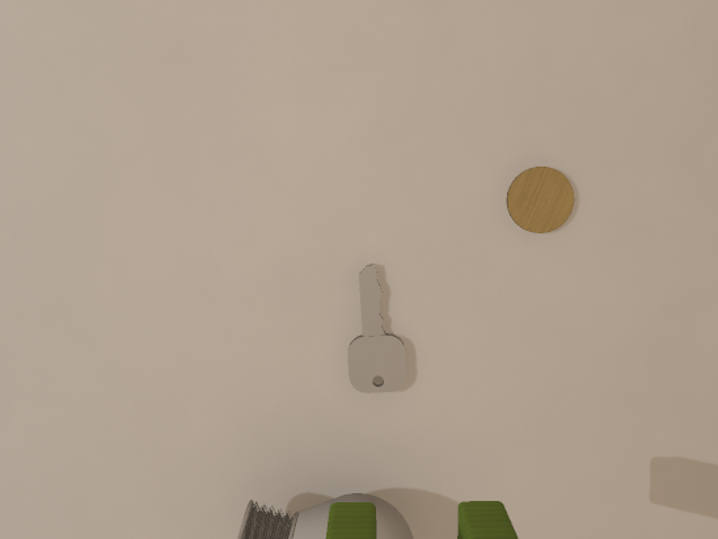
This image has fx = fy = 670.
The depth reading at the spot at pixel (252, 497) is 9.5 inches.
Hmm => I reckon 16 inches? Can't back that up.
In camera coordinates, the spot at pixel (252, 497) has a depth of 9.5 inches.
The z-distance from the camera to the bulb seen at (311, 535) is 8.4 inches.
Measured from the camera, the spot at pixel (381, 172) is 8.9 inches away.
